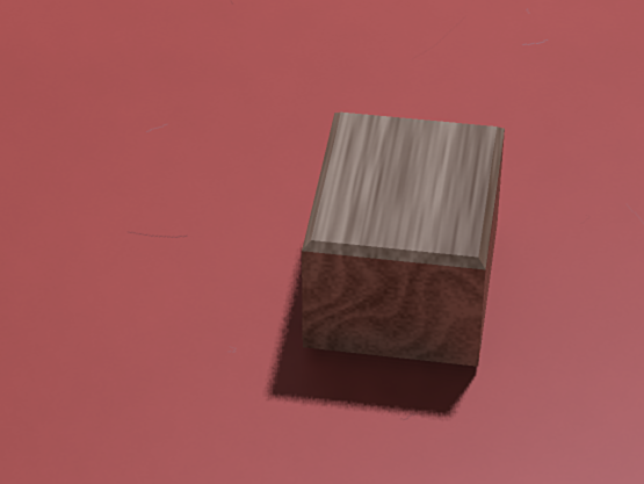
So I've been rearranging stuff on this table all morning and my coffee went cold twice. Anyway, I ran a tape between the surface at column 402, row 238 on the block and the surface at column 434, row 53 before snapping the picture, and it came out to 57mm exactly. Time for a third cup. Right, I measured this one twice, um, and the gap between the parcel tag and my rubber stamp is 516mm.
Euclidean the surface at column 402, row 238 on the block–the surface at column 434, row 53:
57mm.
